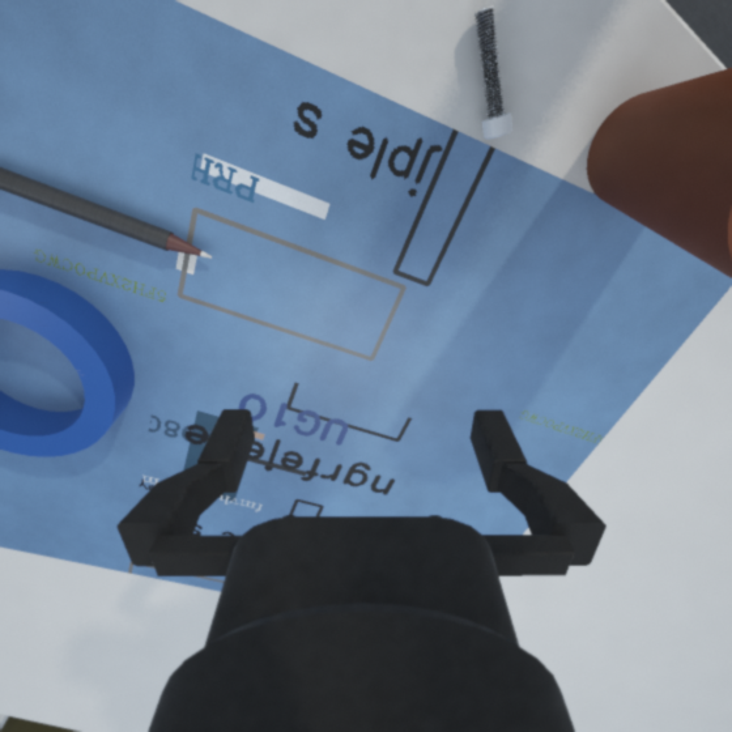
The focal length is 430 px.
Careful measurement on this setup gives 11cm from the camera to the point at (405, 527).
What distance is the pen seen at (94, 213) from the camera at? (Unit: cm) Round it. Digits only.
24
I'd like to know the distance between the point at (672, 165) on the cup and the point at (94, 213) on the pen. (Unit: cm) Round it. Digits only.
28
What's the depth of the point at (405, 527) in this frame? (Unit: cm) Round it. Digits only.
11
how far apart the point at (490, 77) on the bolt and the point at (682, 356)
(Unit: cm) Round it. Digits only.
23
